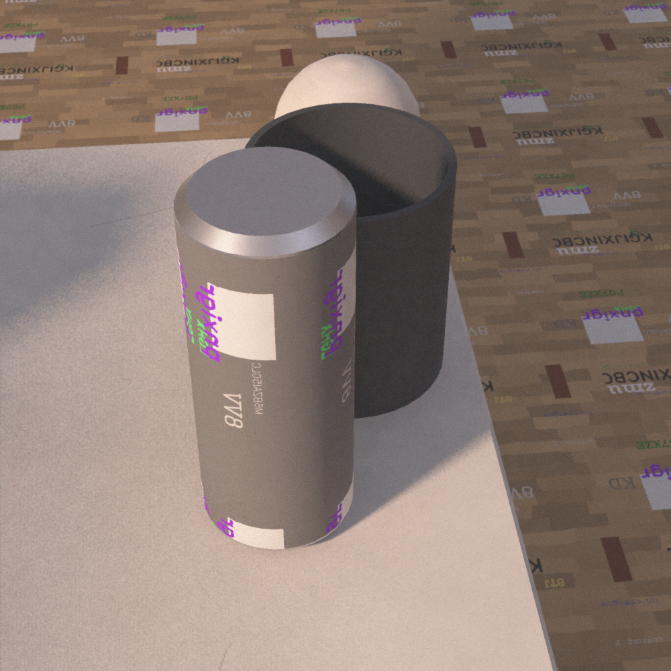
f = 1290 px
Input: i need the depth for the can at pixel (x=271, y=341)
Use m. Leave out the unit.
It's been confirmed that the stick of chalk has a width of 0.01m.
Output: 0.37
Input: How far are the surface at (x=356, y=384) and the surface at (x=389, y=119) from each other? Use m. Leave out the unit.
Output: 0.1
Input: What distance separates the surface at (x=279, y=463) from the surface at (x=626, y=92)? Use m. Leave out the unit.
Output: 1.86
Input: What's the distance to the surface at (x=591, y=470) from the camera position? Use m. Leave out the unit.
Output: 1.5
